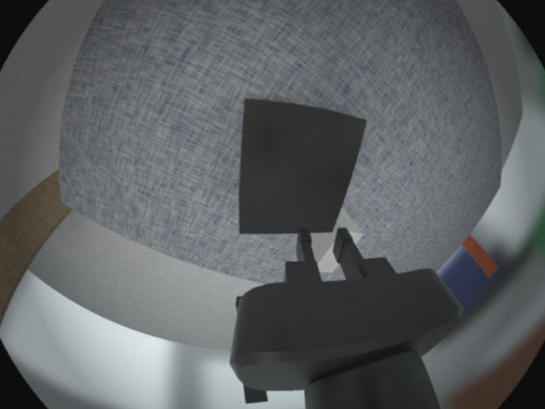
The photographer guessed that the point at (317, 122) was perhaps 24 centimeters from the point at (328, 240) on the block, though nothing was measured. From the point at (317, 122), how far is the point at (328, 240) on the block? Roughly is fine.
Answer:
22 centimeters.
